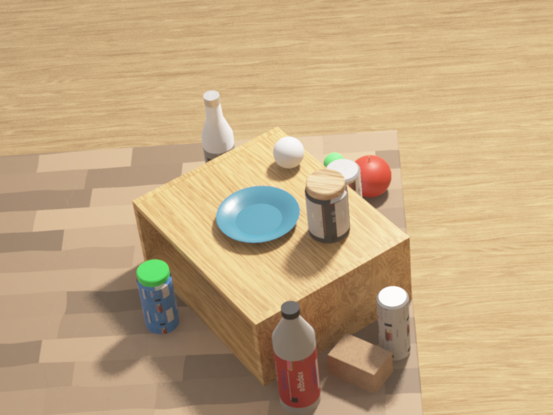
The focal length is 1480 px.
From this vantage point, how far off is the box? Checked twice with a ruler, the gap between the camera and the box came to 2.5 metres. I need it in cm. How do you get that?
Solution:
Depth = 250.0 cm (from the question)
No estimate is needed, so the answer is 250.0 cm.
